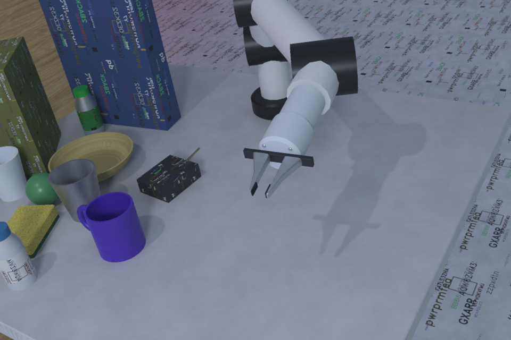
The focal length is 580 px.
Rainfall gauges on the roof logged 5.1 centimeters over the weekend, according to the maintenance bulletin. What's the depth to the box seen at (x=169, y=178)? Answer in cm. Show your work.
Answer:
Real size ≈ 9.4 cm
Edges: (147, 194), (191, 161)
Size in the image = √((191 − 147)² + (194 − 161)²) = 55 px
Depth = focal length × real size / size in the image = 580 × 9.4 / 55 = 99.1 cm
